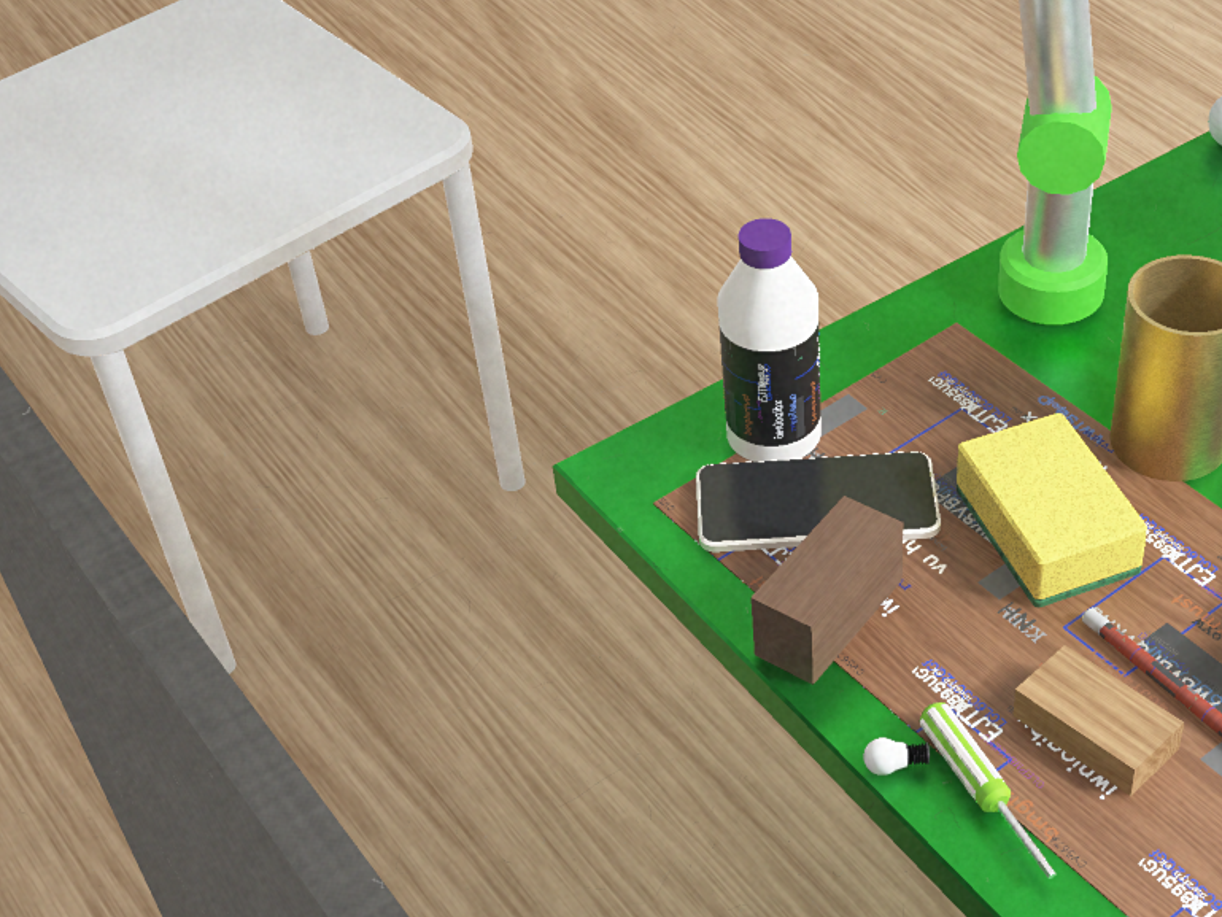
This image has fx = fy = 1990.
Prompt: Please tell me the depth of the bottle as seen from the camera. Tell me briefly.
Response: The camera is separated from the bottle by 1154mm.

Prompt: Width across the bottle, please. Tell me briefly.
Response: Edge to edge, the bottle spans 56mm.

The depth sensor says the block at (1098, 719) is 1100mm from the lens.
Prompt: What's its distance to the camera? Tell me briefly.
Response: The scene depth at the block at (1098, 719) is 1100mm.

